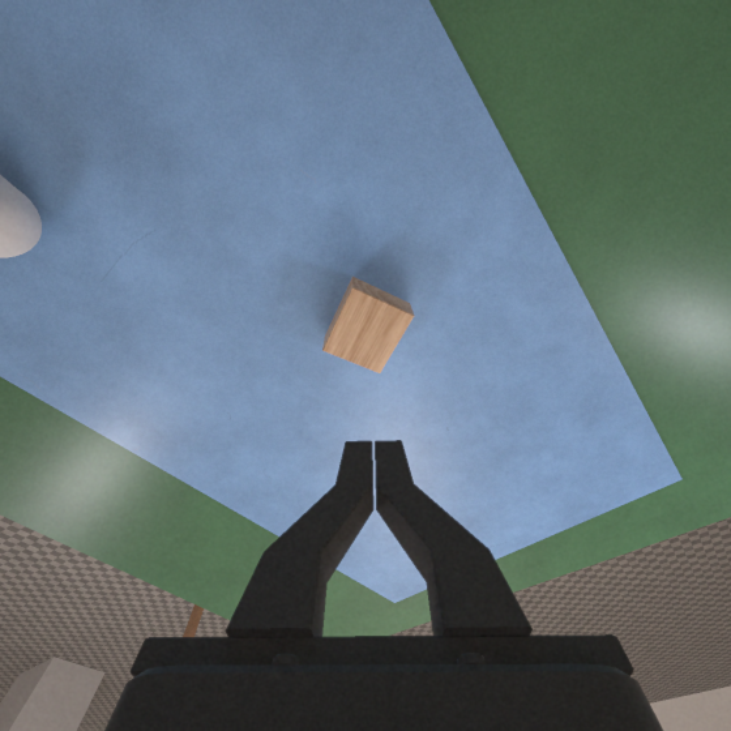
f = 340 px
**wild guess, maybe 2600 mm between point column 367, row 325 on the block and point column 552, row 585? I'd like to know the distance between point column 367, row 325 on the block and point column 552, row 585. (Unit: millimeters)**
2199 mm

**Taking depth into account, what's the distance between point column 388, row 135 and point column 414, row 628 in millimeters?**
2487 mm

